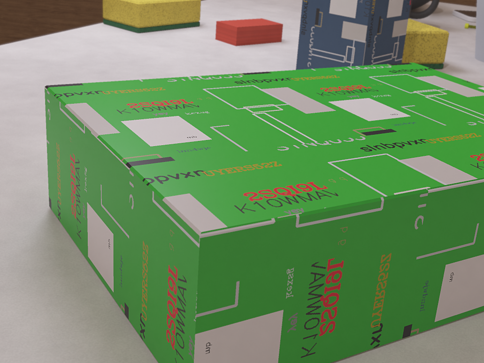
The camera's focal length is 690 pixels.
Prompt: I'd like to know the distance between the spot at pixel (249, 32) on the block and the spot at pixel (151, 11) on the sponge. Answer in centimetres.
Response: 11.5

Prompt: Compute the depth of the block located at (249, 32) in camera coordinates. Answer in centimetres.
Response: 76

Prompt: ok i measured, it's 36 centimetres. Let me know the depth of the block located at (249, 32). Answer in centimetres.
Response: 36

